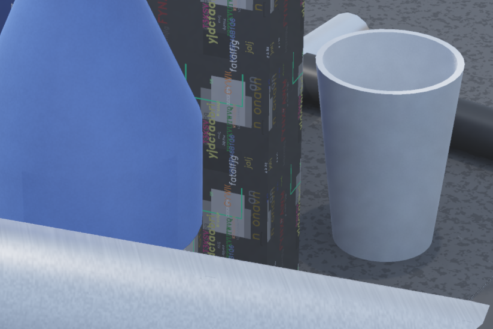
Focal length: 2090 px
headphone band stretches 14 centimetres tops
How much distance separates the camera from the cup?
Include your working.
True span ≈ 5.6 cm
Edges: (322, 133), (447, 156)
Span in the image = √((447 - 322)² + (156 - 133)²) = 127 px
Depth = focal length · true span / span in the image = 2090 · 5.6 / 127 = 92.2 cm
